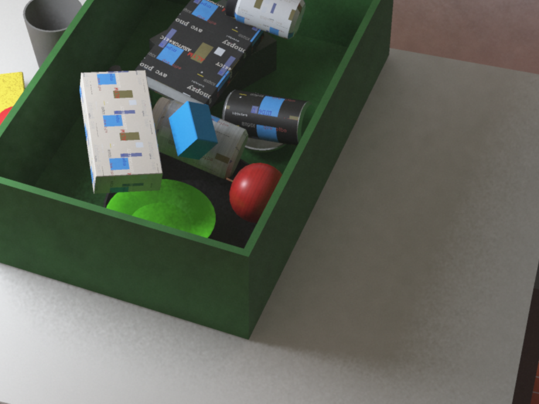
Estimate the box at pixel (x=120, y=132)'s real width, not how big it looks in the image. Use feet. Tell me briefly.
Roughly 0.3 feet.
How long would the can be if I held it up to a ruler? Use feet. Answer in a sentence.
It's 0.4 feet long.
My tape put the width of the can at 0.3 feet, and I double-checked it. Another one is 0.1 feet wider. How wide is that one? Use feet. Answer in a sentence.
It works out to 0.4 feet.
